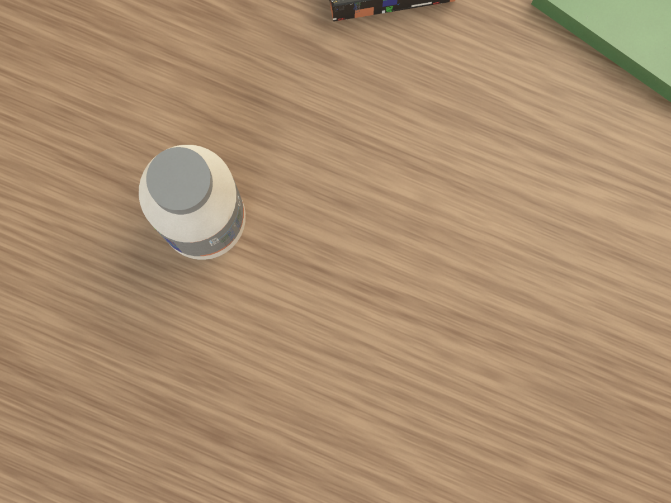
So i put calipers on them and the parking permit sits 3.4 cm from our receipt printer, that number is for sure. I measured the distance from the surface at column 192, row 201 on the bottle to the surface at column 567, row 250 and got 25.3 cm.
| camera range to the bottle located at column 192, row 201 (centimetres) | 74.1 |
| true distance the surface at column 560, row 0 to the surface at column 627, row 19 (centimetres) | 4.2 |
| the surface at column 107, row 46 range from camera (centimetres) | 88.7 |
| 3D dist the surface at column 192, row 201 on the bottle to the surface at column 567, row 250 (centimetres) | 25.3 |
